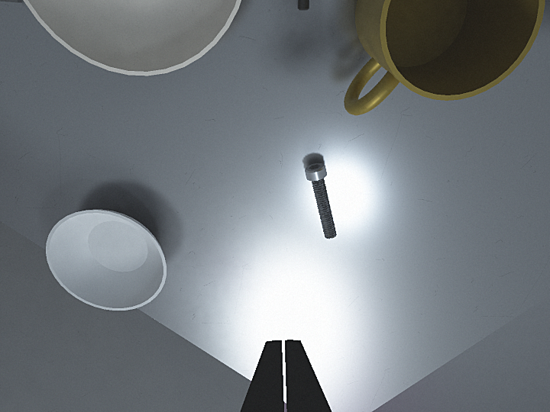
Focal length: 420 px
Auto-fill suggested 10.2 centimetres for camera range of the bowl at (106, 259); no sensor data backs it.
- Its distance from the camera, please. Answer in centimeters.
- The depth is 43.1 centimetres.
